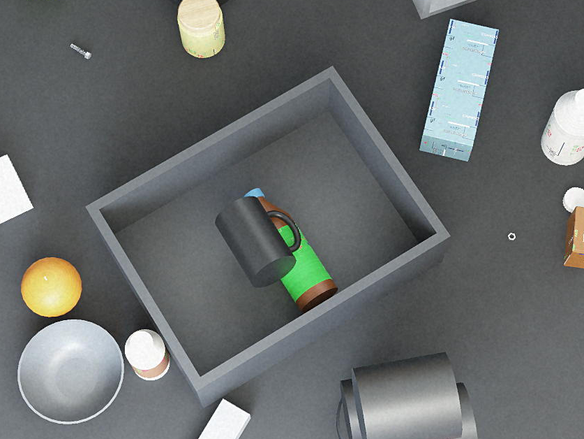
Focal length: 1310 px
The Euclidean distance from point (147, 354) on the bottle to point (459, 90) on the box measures 0.6 m.
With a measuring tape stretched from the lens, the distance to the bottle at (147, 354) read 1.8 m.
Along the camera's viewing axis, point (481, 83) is 2 m out.
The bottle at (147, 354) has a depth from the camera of 1.8 m.
